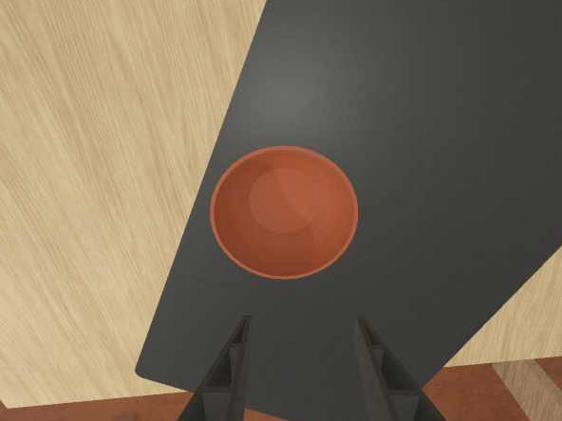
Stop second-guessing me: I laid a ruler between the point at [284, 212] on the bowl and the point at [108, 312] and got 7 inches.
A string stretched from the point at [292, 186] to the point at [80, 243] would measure 7 inches.
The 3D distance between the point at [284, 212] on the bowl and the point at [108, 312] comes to 7 inches.
